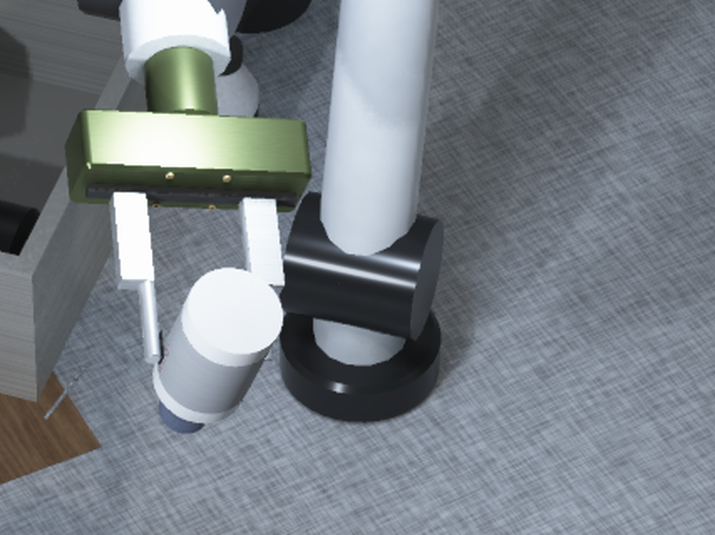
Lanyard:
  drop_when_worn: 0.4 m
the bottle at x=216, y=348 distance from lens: 2.73 m
